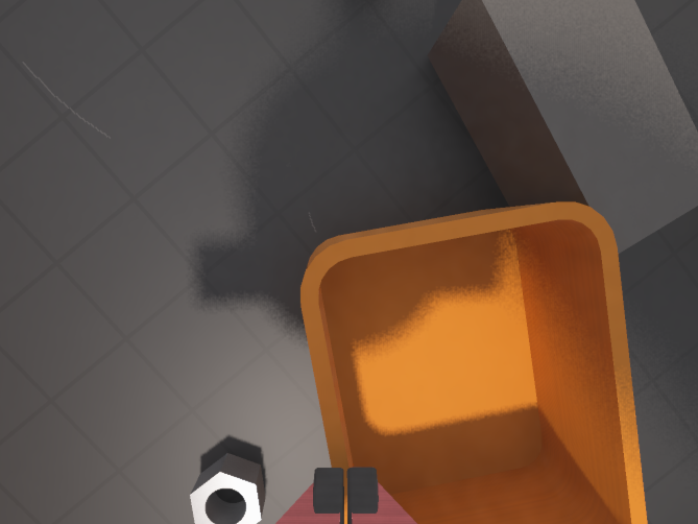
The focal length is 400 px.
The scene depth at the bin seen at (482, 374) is 171 millimeters.
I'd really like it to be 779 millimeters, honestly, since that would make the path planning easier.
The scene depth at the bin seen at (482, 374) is 171 millimeters.
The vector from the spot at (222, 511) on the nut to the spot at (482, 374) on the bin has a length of 122 millimeters.
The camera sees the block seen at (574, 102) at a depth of 118 millimeters.
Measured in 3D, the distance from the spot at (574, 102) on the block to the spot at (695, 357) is 139 millimeters.
